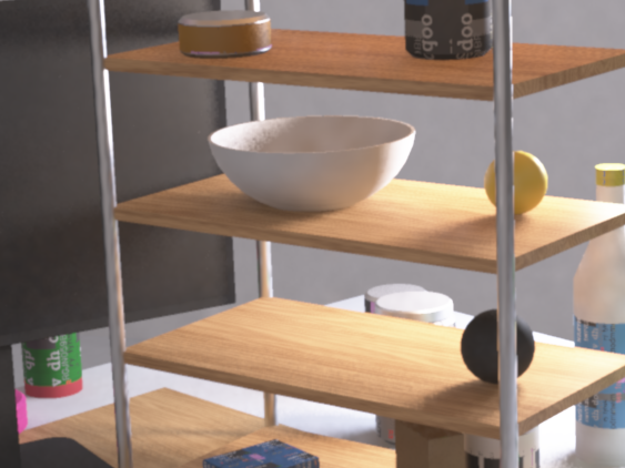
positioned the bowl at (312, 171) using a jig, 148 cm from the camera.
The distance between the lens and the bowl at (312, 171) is 148 cm.
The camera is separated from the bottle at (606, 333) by 165 cm.
